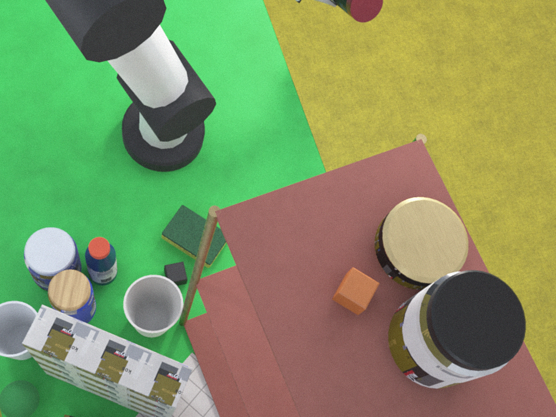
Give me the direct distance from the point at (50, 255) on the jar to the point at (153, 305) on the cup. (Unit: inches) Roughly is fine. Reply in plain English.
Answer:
Somewhere around 8 inches.
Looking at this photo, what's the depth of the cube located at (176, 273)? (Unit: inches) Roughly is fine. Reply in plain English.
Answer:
I'd say 49 inches.
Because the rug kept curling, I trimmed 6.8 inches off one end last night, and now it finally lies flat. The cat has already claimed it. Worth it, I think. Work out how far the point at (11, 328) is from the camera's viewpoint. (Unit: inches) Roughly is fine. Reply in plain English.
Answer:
About 47 inches from the camera.
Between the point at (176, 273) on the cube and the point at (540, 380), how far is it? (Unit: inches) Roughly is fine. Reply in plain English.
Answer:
~26 inches
